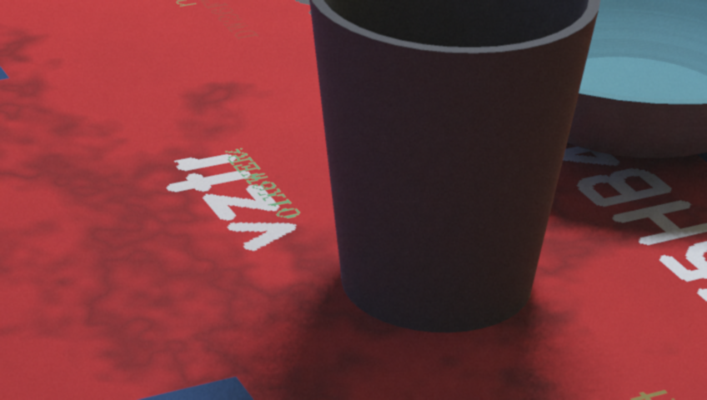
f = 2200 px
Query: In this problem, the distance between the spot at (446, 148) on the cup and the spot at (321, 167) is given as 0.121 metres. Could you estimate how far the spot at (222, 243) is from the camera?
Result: 0.633 metres.
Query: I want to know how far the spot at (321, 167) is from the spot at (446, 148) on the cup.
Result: 0.121 metres.
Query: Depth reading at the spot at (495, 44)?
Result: 0.613 metres.
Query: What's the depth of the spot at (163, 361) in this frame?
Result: 0.578 metres.
